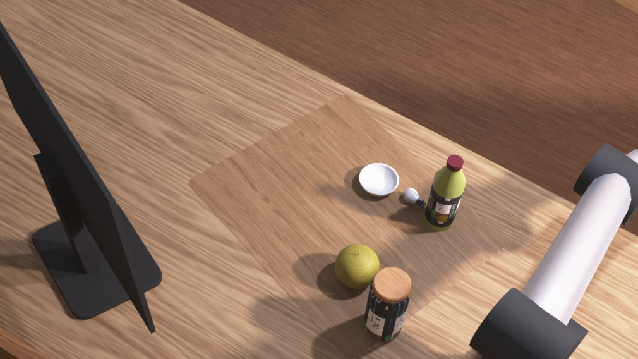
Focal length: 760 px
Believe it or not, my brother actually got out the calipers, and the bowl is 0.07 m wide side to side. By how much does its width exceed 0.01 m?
0.06 m.
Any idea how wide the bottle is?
About 0.05 m.
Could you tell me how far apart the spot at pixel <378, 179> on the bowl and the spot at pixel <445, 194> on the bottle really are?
About 0.17 m.
